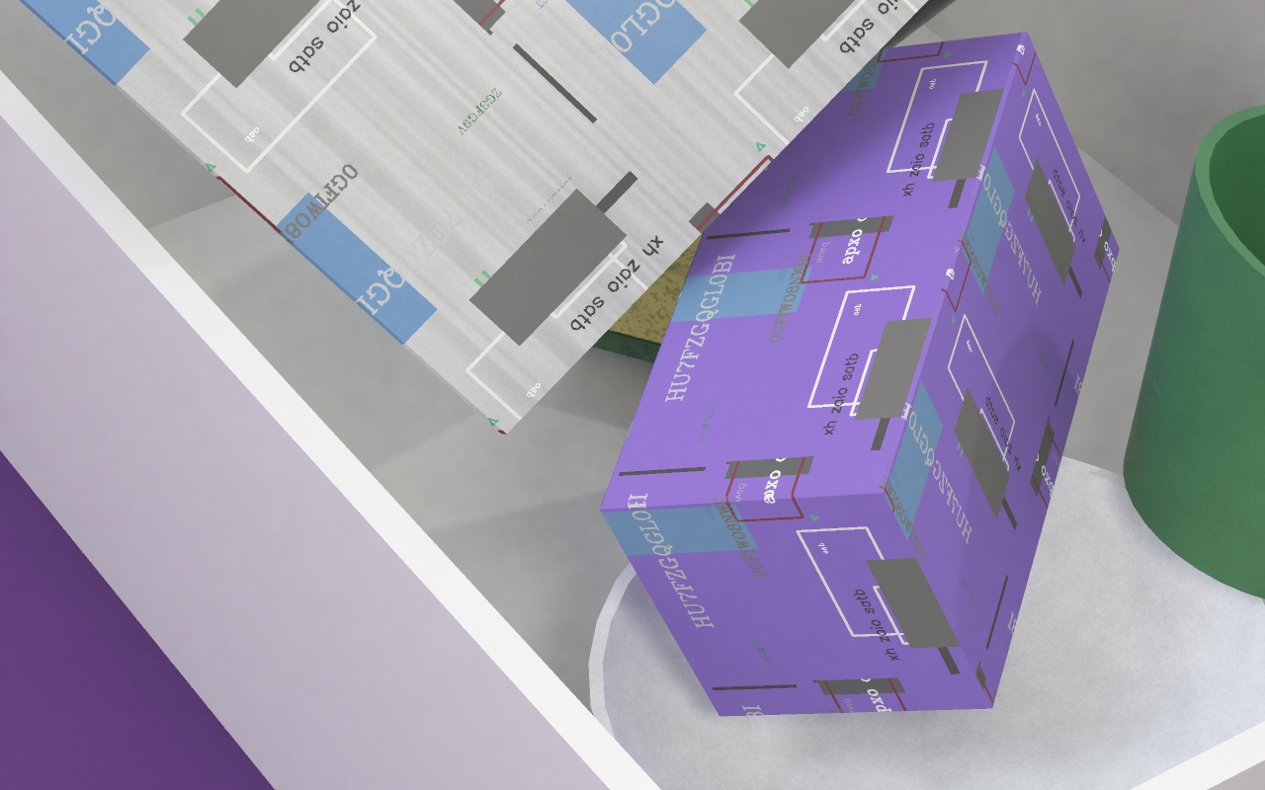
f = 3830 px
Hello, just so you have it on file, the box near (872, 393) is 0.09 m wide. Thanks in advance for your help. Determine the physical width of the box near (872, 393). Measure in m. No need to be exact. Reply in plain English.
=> 0.09 m wide.
